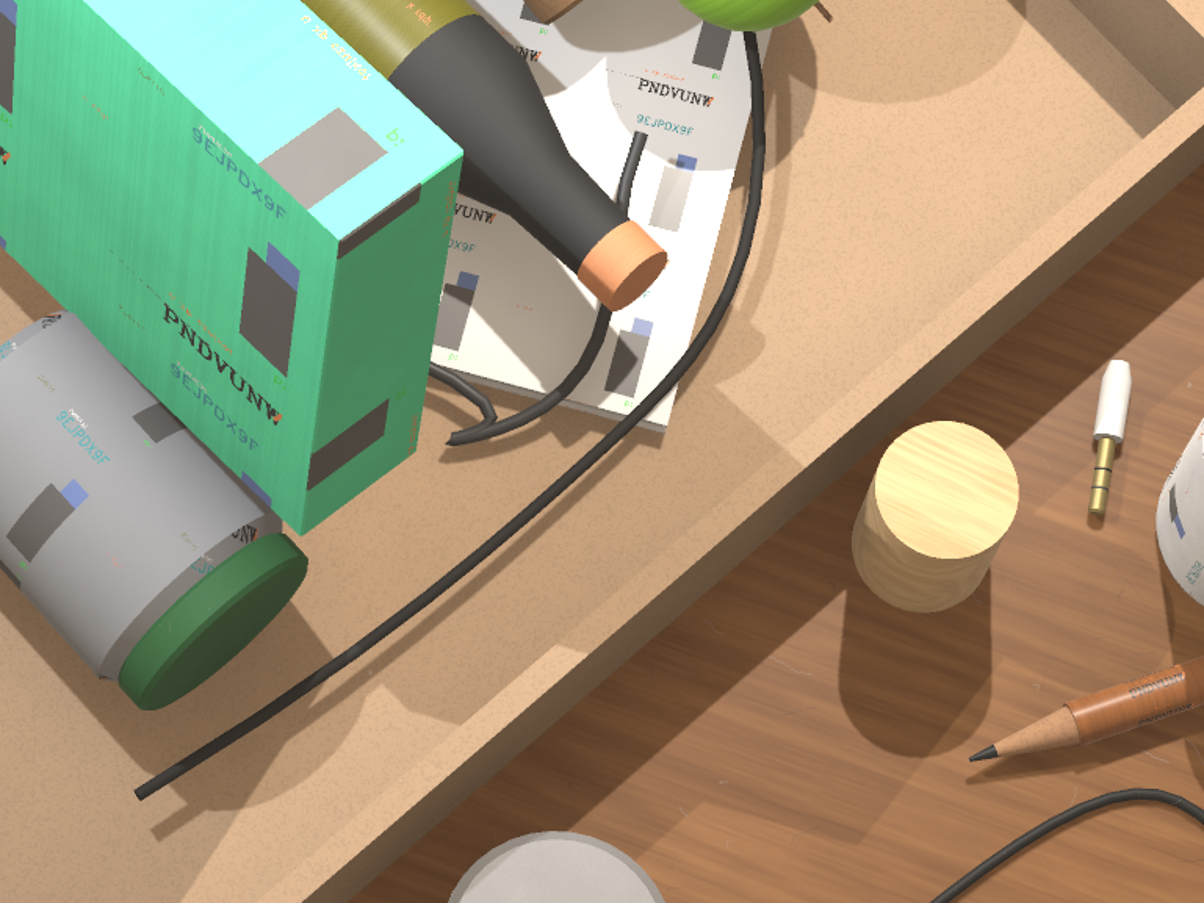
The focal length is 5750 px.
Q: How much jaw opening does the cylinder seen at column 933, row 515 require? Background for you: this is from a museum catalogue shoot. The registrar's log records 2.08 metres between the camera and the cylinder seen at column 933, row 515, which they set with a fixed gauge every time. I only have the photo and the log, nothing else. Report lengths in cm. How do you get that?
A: Depth = 208.0 cm (from the question)
Edge pixels: (871, 485), (997, 548)
Span in pixels = √((997 - 871)² + (548 - 485)²) = 141 px
True span = depth × span in pixels / focal length = 208.0 × 141 / 5750 = 5.1 cm
